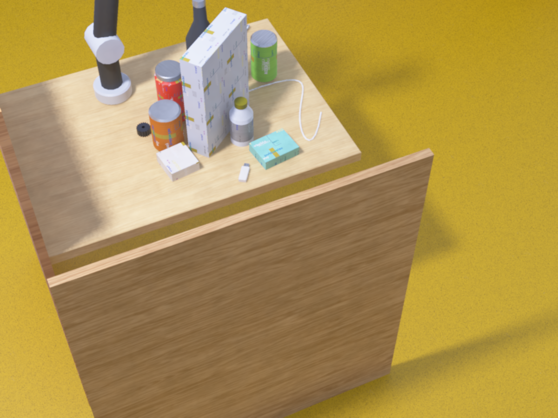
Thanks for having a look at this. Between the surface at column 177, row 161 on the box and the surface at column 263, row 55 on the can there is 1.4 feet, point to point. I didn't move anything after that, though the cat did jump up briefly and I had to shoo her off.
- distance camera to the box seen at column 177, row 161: 8 feet
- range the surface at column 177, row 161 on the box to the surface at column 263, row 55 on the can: 1.4 feet
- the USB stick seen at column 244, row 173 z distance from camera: 8 feet
